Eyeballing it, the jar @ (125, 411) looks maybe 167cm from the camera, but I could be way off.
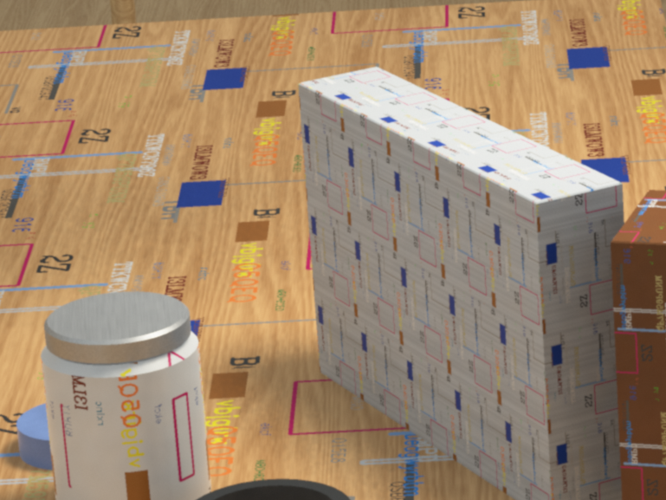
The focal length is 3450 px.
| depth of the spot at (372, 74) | 211cm |
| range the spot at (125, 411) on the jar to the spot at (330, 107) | 25cm |
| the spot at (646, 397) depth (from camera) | 184cm |
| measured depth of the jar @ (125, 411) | 192cm |
